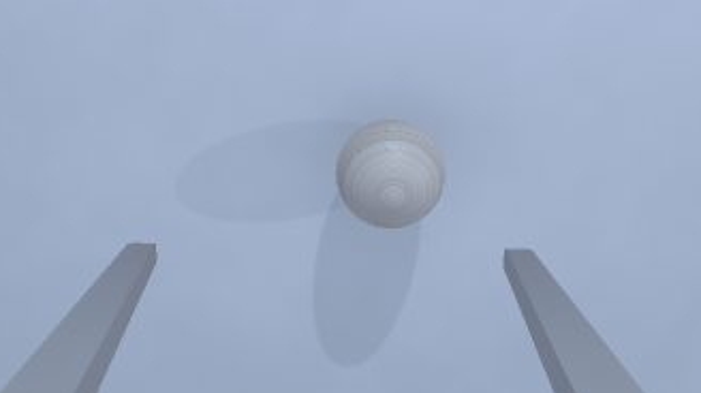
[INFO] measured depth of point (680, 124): 28.7 centimetres
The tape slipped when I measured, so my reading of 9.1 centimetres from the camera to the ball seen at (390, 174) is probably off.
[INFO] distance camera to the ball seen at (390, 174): 25.2 centimetres
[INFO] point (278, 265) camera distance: 31.6 centimetres
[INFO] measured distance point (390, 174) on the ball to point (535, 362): 14.1 centimetres
